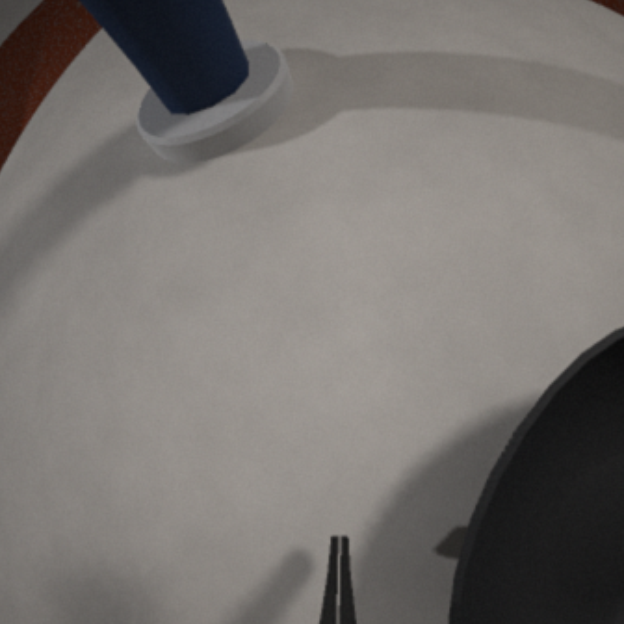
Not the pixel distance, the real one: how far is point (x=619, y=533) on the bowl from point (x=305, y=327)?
Somewhere around 17 centimetres.
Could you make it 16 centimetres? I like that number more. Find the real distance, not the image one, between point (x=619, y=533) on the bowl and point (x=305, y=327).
Around 17 centimetres, point to point.
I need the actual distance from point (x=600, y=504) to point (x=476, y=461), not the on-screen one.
My estimate is 6 centimetres.
